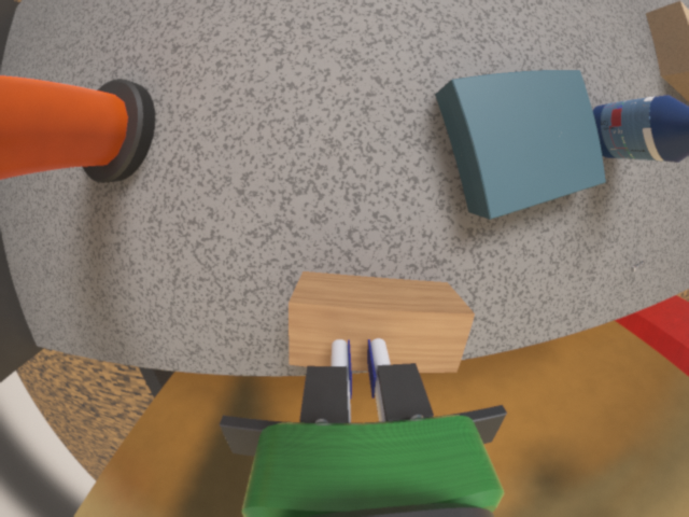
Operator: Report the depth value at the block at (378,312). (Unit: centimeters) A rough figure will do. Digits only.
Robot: 16
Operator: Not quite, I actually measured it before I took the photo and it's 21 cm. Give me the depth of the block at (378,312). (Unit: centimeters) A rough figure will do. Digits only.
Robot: 21
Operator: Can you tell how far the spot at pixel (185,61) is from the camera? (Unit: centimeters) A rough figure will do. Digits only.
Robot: 21
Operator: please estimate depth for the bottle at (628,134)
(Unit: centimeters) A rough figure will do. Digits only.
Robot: 17
